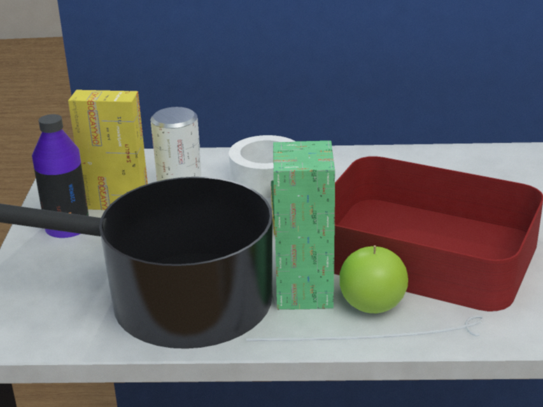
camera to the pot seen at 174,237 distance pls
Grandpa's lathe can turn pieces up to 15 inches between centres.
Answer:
46 inches or so.
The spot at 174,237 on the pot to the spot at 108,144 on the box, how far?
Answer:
My estimate is 7 inches.
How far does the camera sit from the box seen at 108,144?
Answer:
Approximately 49 inches.
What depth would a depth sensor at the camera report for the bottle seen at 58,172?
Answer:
47 inches from the camera.
